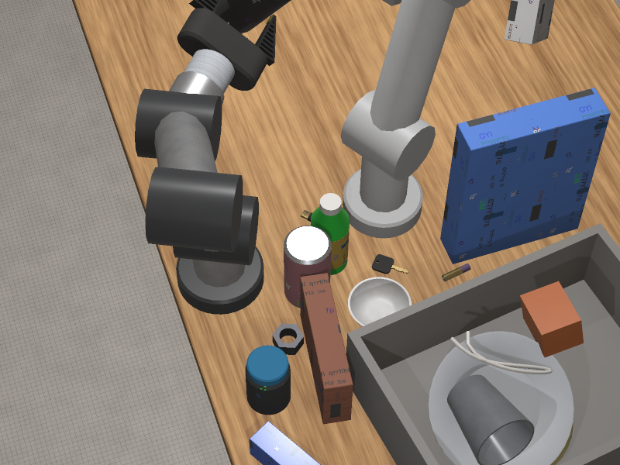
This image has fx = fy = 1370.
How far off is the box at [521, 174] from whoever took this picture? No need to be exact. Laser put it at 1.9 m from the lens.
No need to estimate: it's 1.9 m.
